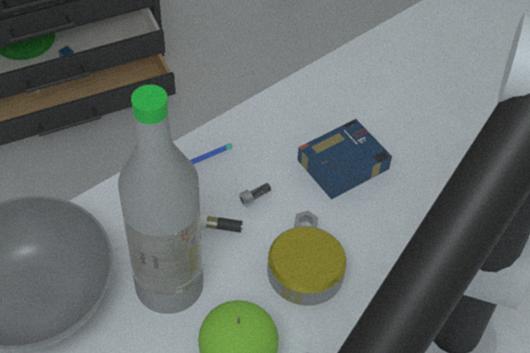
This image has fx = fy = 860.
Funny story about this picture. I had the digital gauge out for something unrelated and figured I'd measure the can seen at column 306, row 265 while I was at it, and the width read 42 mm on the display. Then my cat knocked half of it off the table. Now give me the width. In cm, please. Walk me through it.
Real span = 4.2 cm, as given
No estimate is needed, so the answer is 4.2 cm.
